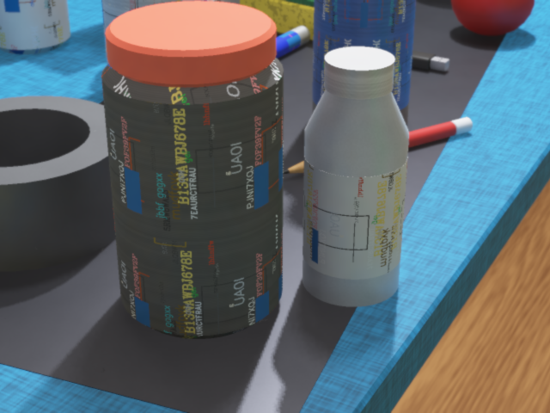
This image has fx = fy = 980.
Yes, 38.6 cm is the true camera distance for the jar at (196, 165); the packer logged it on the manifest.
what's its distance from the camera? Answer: 38.6 cm
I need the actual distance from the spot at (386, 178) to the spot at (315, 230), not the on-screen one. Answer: 4.2 cm
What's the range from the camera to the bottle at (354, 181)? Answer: 42.5 cm
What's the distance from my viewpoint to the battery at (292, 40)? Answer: 76.4 cm
